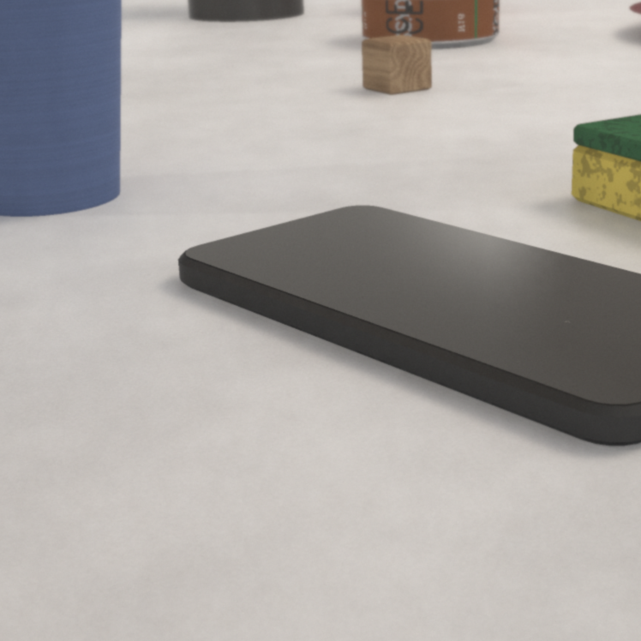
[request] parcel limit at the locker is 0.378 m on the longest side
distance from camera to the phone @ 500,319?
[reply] around 0.26 m
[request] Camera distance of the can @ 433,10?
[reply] around 0.7 m
